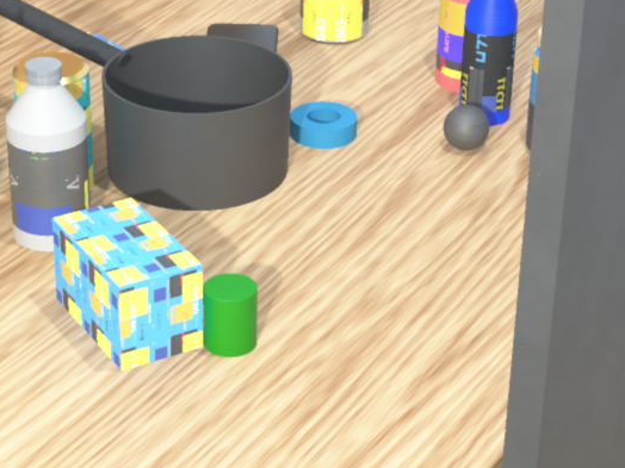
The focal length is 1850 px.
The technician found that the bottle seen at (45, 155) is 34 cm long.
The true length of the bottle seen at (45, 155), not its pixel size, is 34 cm.
